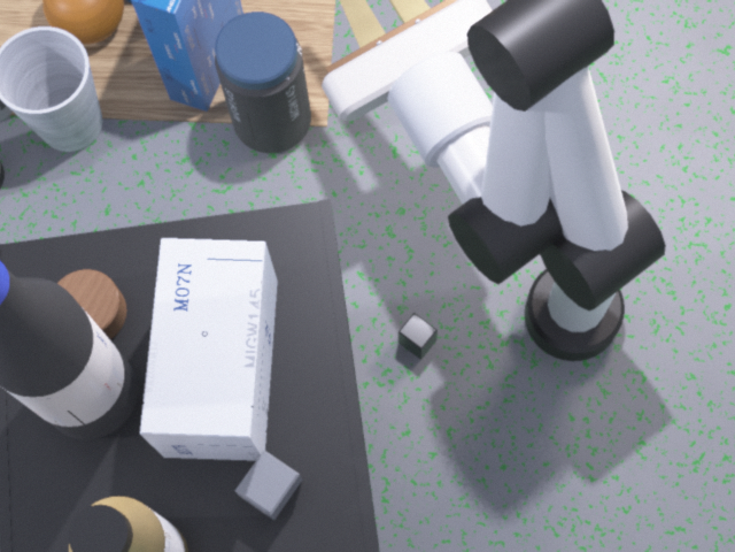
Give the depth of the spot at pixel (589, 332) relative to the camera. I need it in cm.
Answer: 101.3
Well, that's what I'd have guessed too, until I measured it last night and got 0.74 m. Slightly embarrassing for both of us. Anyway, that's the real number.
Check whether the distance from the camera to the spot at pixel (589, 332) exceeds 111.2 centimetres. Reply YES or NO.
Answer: NO
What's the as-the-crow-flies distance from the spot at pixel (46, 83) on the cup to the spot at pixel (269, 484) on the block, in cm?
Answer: 39.8
